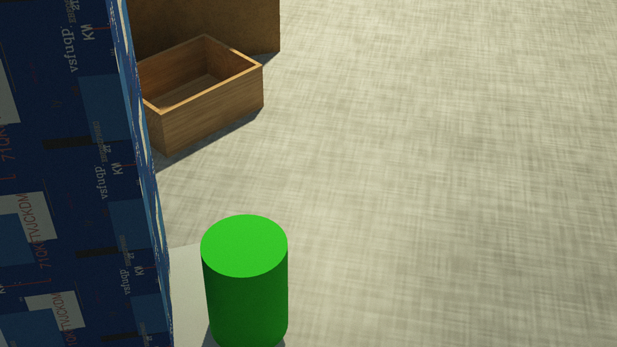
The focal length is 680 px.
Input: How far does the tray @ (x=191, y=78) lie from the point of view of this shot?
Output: 66.6 cm
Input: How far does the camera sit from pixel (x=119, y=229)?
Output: 25.2 cm
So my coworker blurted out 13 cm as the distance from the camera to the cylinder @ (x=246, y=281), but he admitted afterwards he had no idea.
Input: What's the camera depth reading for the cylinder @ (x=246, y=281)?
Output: 28.4 cm
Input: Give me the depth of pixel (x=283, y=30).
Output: 75.5 cm
